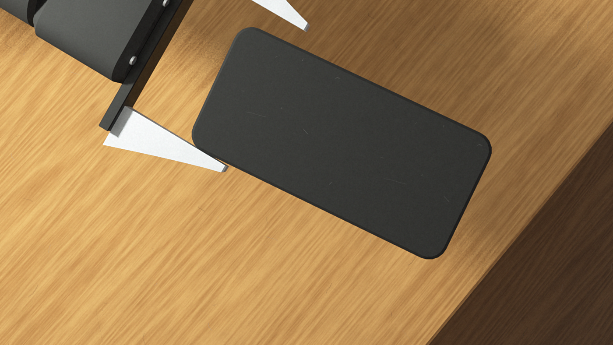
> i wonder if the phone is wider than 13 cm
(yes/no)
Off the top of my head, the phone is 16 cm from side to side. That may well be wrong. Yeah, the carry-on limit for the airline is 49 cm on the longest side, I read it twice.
No.
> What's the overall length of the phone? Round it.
It's about 14 cm long.
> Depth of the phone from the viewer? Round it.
Roughly 64 cm.
